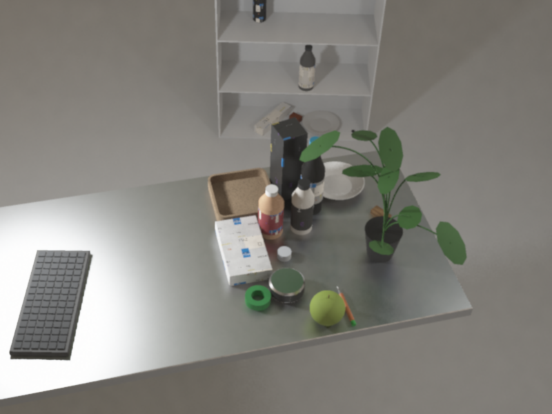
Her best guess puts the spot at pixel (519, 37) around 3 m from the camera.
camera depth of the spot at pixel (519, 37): 4.13 m.
